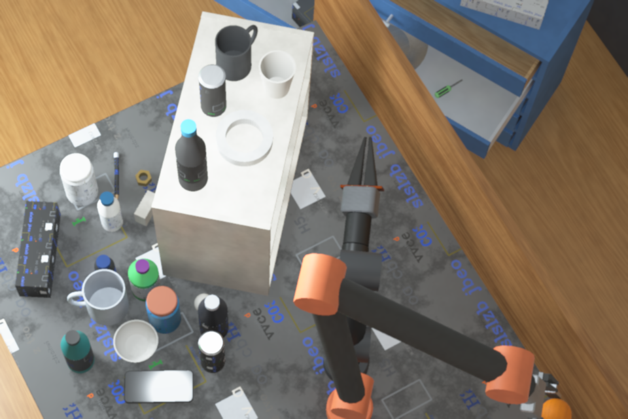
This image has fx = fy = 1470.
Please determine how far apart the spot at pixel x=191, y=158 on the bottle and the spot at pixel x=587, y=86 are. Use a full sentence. In the real scene, the spot at pixel x=191, y=158 on the bottle and the spot at pixel x=587, y=86 are separated by 1.77 metres, point to point.
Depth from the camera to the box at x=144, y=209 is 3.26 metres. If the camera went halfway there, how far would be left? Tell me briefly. Going by the figure you gave, it's 1.63 metres.
